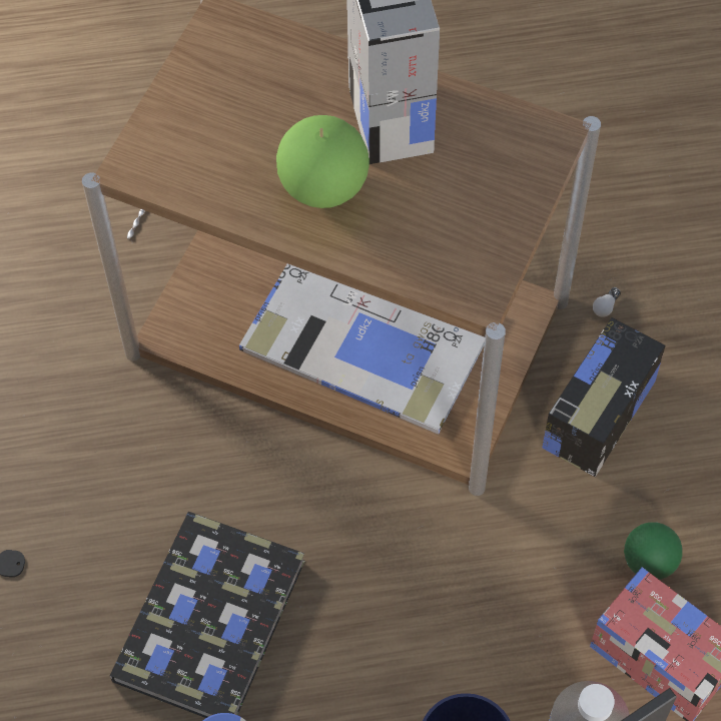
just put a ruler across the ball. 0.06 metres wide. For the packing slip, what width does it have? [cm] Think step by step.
True size = 6.0 cm (your figure)
No estimate is needed, so the answer is 6.0 cm.
